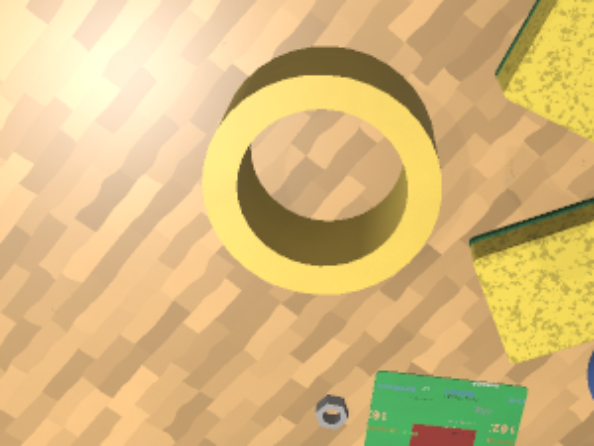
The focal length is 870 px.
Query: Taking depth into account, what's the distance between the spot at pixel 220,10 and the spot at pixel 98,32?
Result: That's roughly 0.059 m.
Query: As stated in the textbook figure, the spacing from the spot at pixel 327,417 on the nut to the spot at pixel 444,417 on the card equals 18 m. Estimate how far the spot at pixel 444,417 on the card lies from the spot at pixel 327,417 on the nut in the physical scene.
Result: I think there's been a mix-up: it looks like 0.066 m, not 18 m.
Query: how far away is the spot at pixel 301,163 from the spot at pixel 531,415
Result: About 0.199 m, straight-line.
